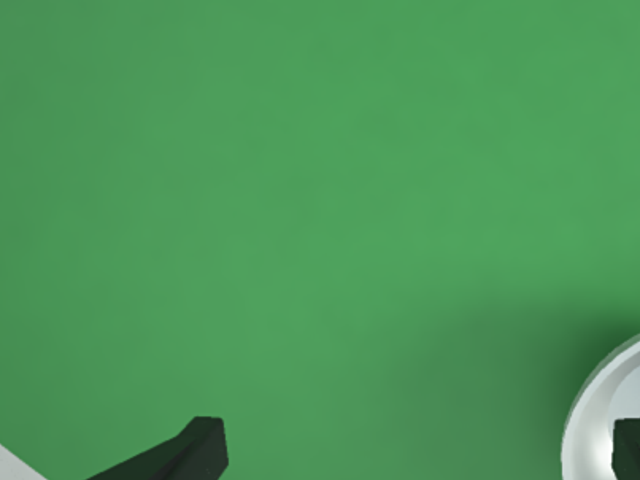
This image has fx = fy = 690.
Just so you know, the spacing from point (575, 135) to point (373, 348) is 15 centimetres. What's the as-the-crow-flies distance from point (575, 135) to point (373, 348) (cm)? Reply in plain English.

15 centimetres, going by the figure you gave.

